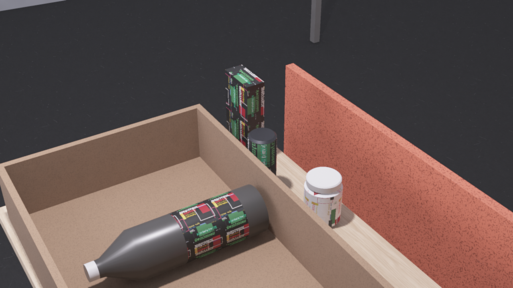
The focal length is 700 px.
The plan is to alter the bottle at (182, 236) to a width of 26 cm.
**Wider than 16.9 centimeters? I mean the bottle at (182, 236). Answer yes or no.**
no

